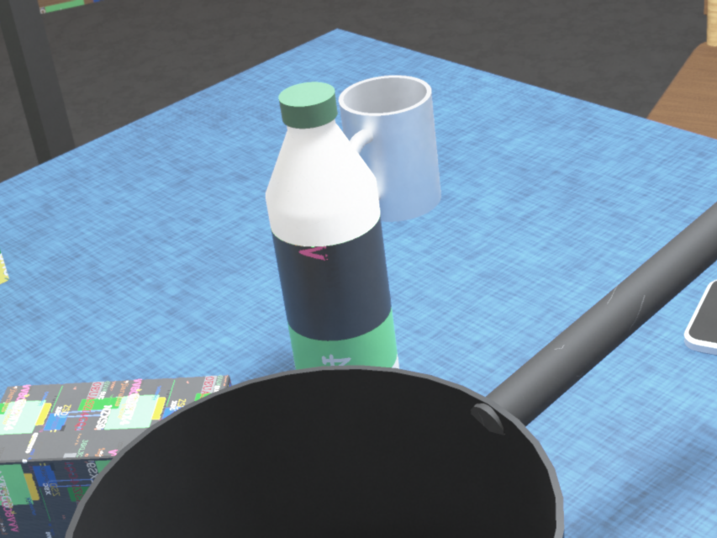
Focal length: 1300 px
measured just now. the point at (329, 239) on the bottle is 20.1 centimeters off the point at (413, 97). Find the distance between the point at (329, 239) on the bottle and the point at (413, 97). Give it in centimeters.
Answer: From what you told me, 20.1 centimeters.
